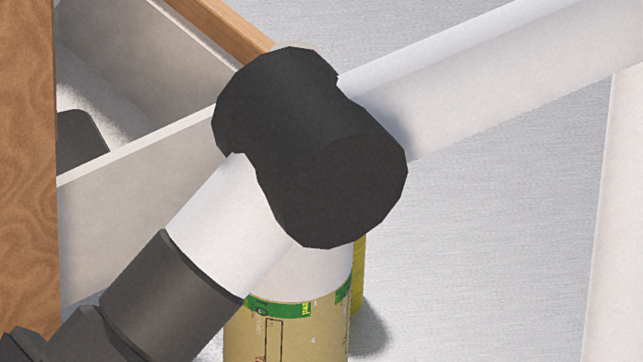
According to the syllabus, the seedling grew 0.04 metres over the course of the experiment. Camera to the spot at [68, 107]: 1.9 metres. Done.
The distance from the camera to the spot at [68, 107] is 1.9 metres.
